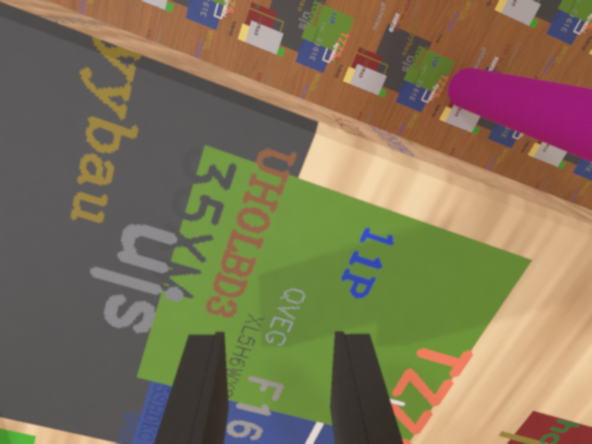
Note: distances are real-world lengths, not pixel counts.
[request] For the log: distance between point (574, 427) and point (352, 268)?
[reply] 0.081 m
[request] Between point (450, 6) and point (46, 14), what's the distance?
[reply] About 1.01 m apart.
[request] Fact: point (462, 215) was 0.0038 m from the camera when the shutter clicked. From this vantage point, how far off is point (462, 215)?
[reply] That 0.0038 m doesn't fit this picture. I'd estimate 0.088 m.
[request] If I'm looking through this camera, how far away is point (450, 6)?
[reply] I'd estimate 0.911 m.
